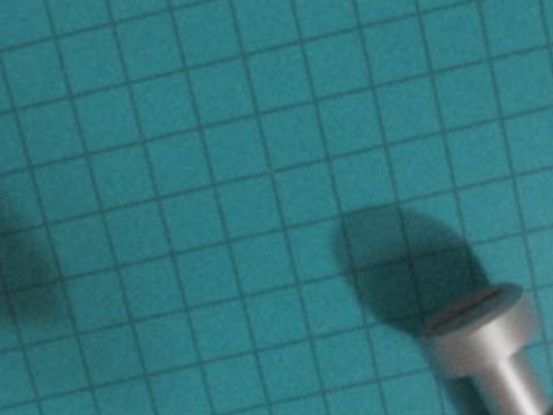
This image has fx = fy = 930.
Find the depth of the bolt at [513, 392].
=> 174 mm
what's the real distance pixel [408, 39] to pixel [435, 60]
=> 7 mm
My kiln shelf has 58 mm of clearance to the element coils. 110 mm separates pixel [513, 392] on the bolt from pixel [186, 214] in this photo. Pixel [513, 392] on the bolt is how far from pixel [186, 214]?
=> 110 mm
